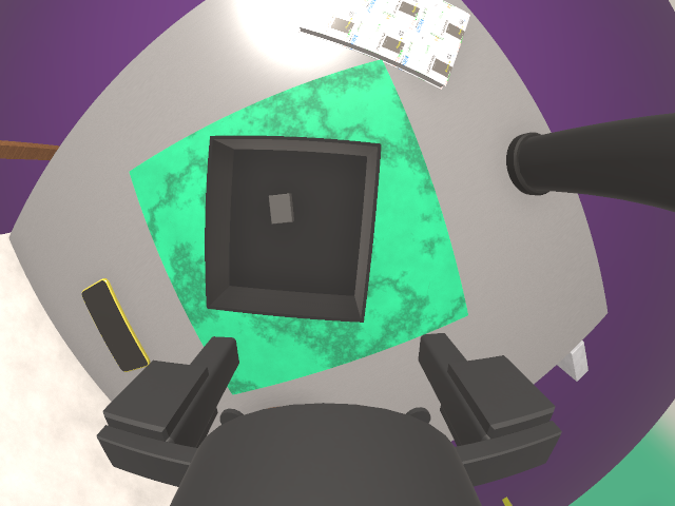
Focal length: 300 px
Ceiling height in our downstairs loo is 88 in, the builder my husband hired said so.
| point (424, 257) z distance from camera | 14.9 in |
